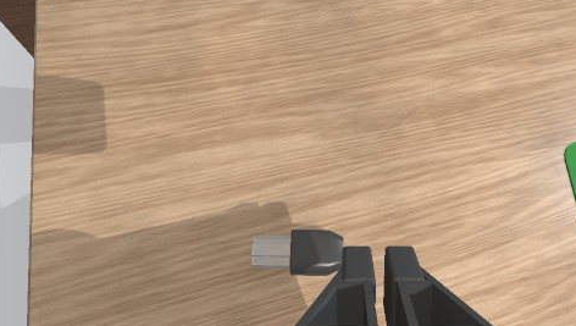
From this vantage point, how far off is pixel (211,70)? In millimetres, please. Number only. 208
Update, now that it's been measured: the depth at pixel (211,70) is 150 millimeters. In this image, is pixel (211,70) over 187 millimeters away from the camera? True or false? False.
